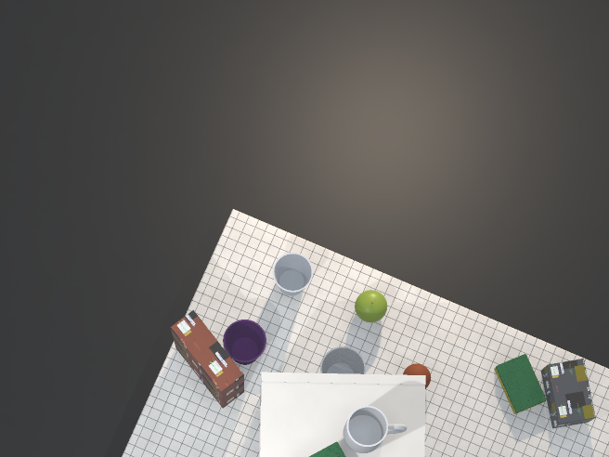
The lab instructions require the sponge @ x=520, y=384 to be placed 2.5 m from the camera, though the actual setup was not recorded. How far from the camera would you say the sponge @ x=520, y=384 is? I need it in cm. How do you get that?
Real span ≈ 10.2 cm
Edge pixels: (509, 360), (530, 407)
Span in the image = √((530 − 509)² + (407 − 360)²) = 51 px
Focal length ≈ 1490 px
Distance from the camera = focal length × real span ÷ span in the image = 1490 × 10.2 ÷ 51 = 298.0 cm
